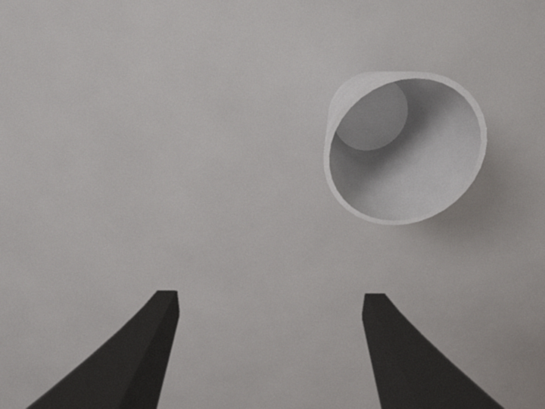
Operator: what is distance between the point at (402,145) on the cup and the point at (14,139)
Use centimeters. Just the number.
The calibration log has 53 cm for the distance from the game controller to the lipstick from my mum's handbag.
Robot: 29.1
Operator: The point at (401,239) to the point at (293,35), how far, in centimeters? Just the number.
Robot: 18.8
